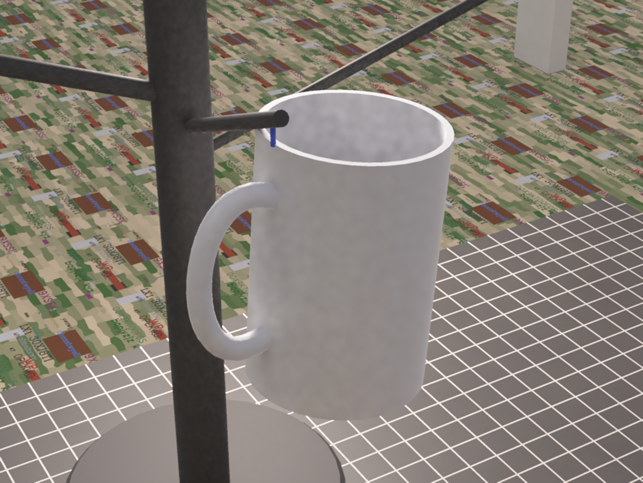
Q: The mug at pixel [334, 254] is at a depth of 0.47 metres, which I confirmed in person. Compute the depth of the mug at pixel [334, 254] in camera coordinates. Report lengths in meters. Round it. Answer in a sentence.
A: Along the camera's viewing axis, the mug at pixel [334, 254] is 0.47 metres out.
